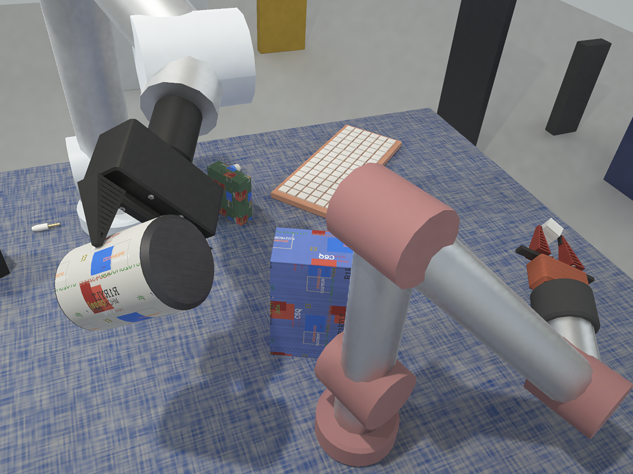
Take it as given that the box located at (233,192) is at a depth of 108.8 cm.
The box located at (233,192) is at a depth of 108.8 cm.
